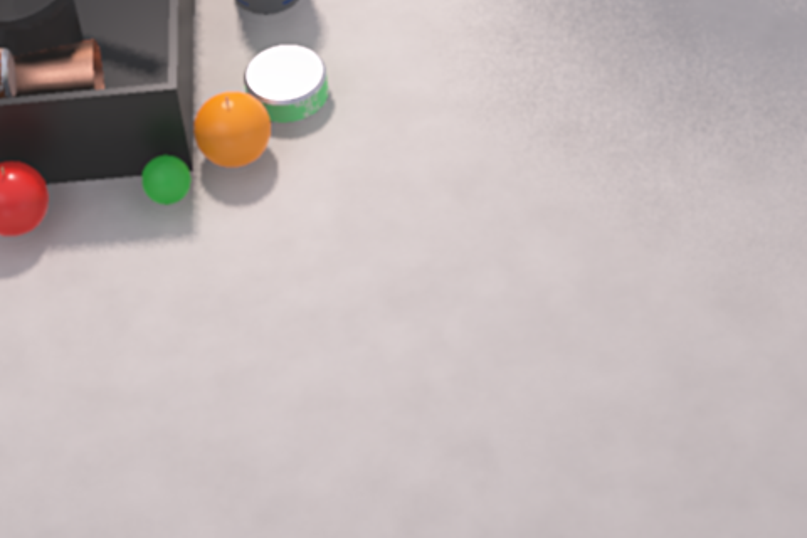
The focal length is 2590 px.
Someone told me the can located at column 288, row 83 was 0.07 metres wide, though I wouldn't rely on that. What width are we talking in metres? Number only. 0.08
